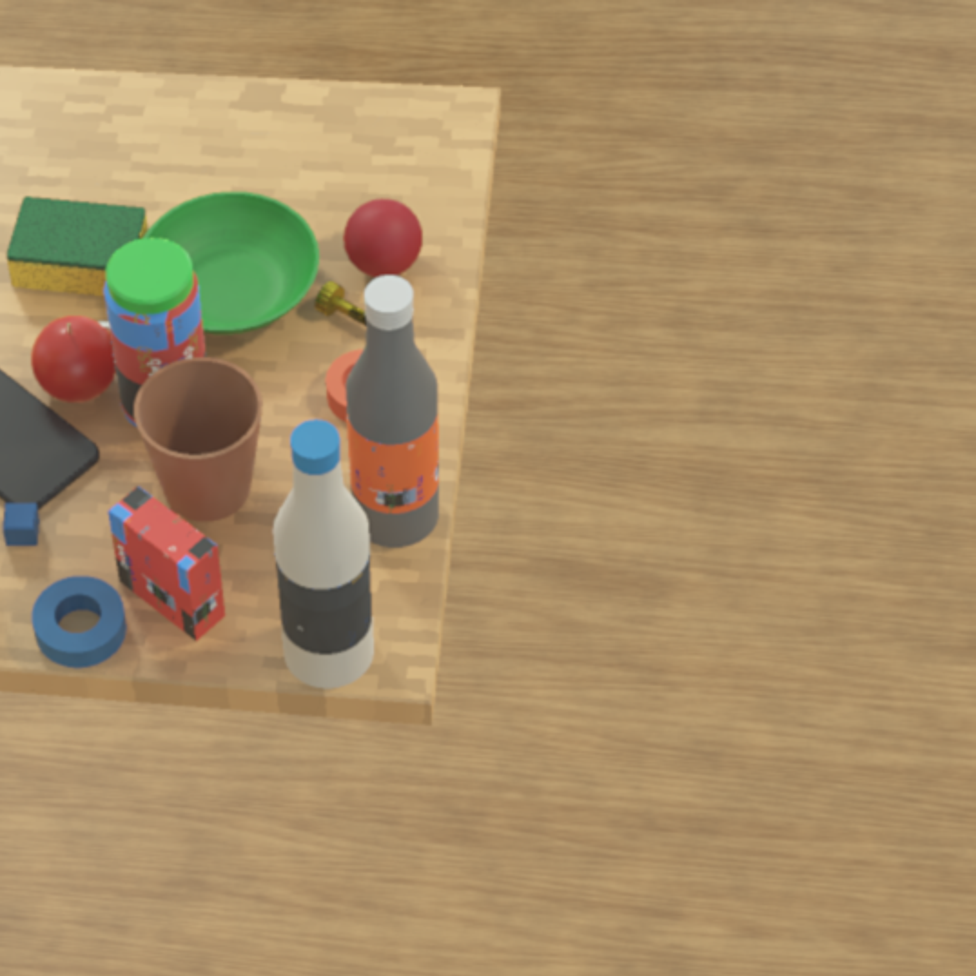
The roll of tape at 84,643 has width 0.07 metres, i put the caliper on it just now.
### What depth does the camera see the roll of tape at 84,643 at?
2.34 metres.

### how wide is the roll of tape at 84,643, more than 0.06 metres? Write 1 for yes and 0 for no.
1

